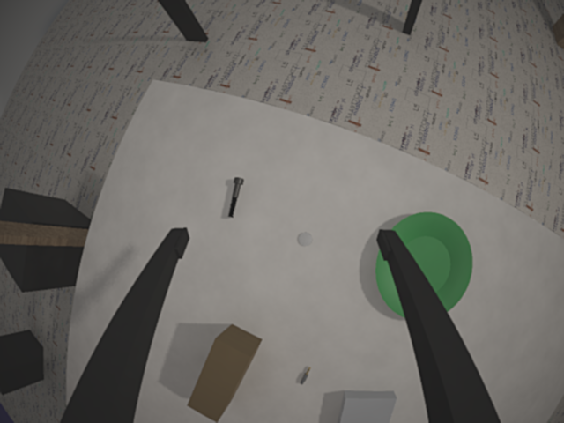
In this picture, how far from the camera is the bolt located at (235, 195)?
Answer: about 0.387m
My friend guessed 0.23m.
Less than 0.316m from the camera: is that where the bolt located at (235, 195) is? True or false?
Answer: false
